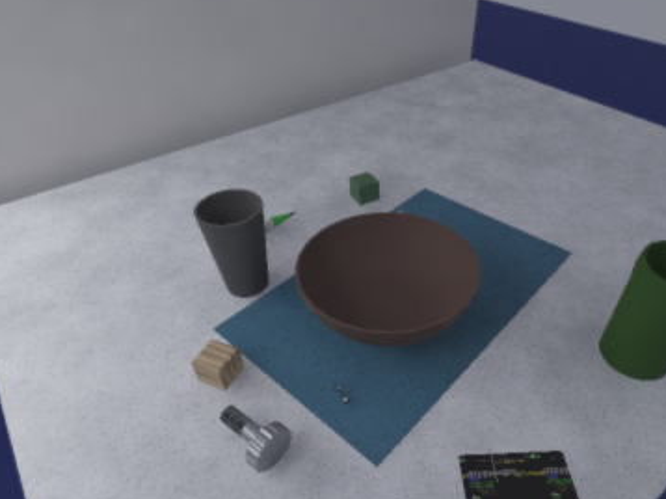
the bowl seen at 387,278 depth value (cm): 53.3
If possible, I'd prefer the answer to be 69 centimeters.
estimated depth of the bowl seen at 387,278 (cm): 53.3
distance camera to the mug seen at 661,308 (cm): 36
